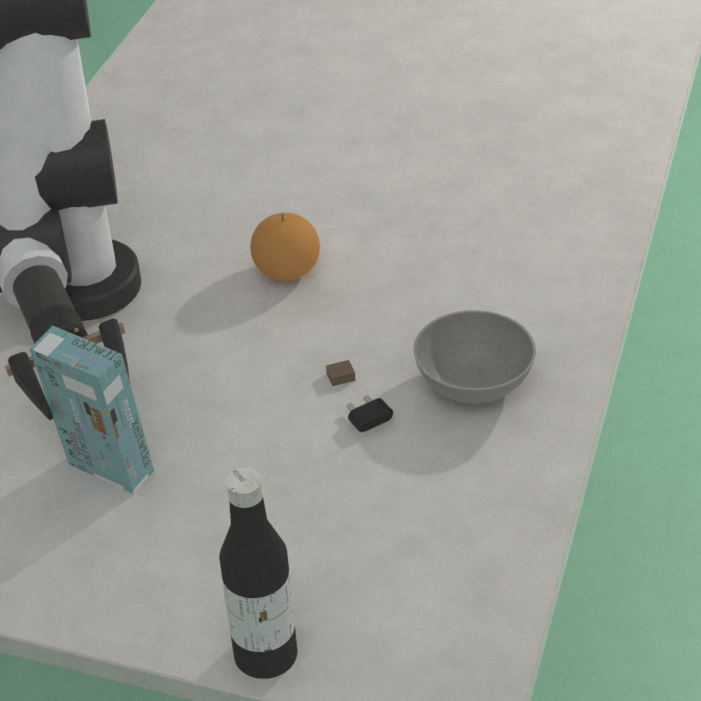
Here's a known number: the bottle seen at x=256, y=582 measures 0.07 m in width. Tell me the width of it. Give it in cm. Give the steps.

Real size = 7.0 cm (as stated)
No estimate is needed, so the answer is 7.0 cm.
